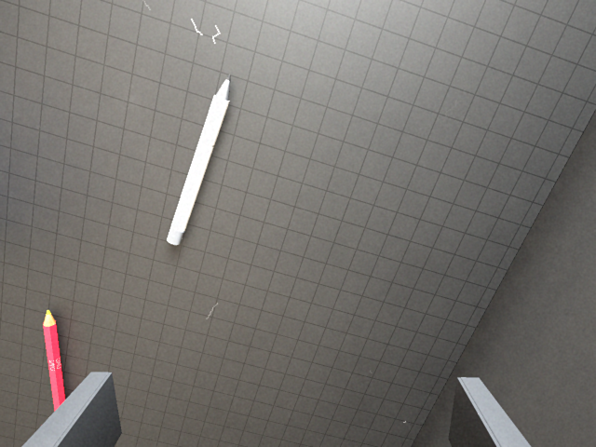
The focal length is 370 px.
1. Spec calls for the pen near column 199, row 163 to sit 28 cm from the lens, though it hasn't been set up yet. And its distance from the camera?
21.5 cm
